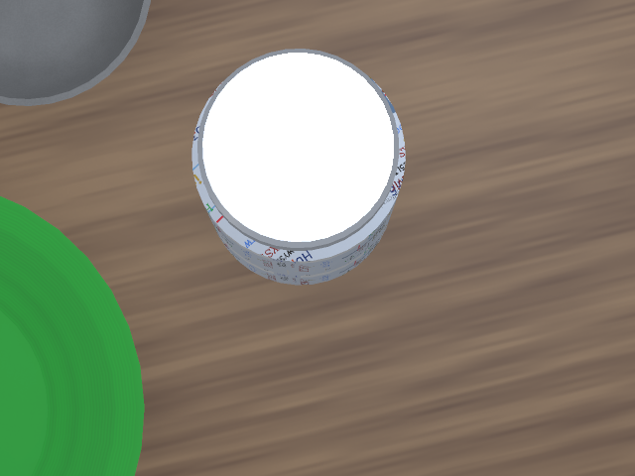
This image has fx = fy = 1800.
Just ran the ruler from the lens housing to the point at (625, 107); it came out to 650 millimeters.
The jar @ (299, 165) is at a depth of 537 millimeters.
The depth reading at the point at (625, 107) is 650 millimeters.
